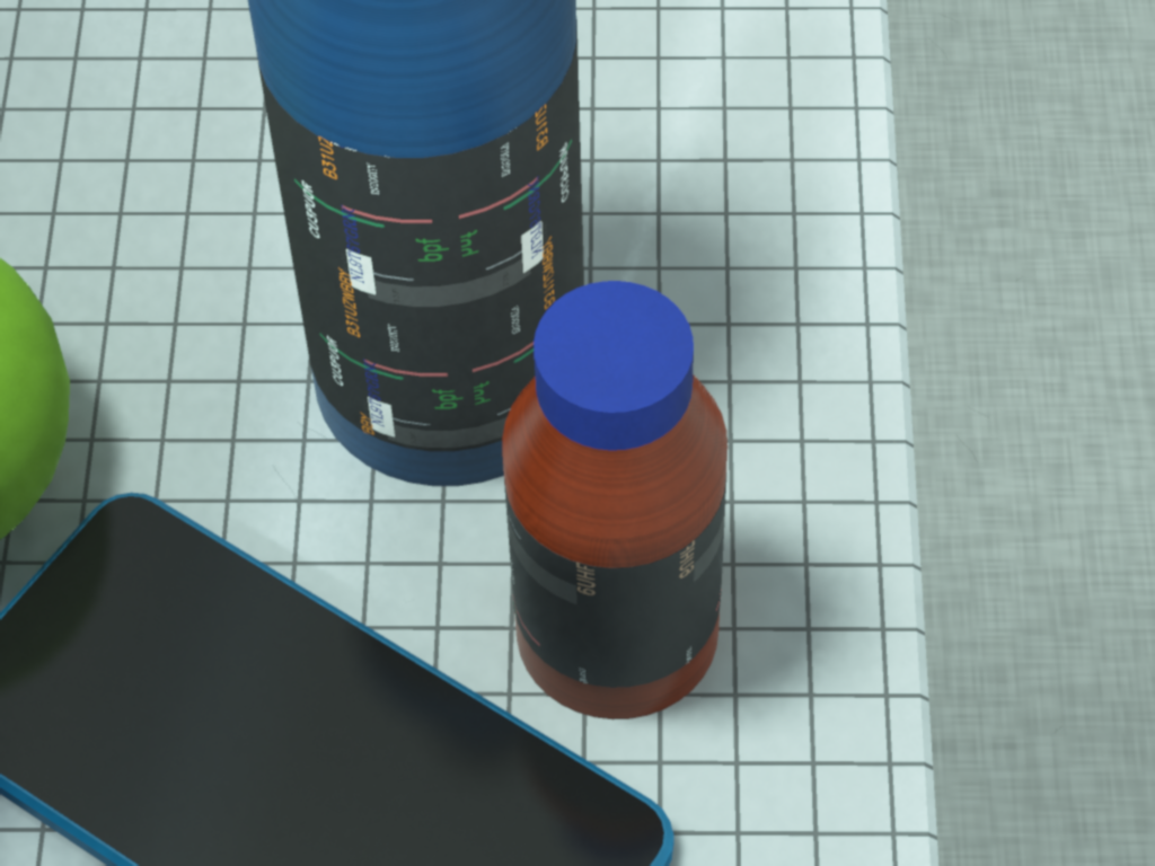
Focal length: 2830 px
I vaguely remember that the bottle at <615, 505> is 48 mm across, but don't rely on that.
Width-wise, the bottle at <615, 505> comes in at 43 mm.
